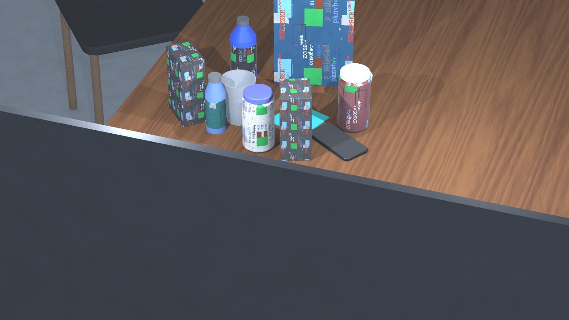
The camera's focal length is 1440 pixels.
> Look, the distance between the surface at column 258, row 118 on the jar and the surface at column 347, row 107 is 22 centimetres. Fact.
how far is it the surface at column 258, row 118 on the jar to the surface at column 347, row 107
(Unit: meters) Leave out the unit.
0.22
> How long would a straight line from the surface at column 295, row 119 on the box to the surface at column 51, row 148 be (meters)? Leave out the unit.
0.69
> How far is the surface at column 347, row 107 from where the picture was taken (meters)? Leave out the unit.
3.28
